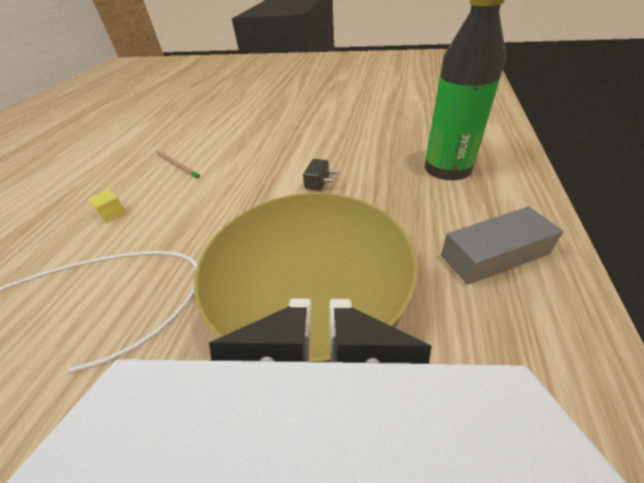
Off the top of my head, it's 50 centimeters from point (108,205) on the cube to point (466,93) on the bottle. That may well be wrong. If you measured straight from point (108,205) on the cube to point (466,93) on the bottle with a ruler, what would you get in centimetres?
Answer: 42.4 centimeters
